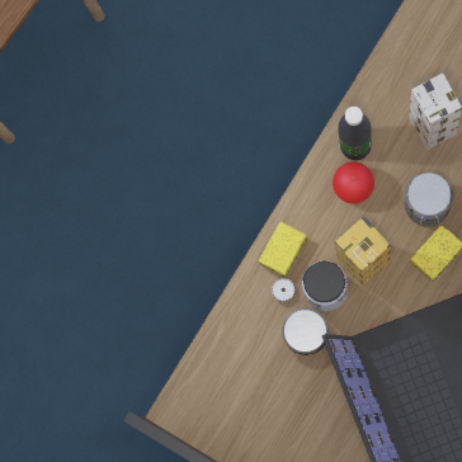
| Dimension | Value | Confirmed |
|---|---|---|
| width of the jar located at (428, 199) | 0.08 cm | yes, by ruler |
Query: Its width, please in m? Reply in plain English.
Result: That 0.08 cm doesn't fit this picture. I'd estimate 0.08 m.
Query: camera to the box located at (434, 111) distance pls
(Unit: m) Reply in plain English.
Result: I'd say 2.64 m.
